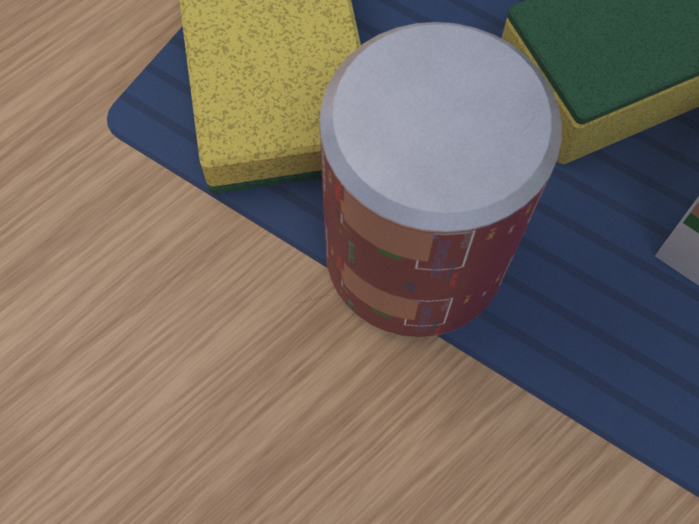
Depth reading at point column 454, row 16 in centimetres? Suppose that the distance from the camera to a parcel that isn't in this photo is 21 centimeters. 41.5 centimetres
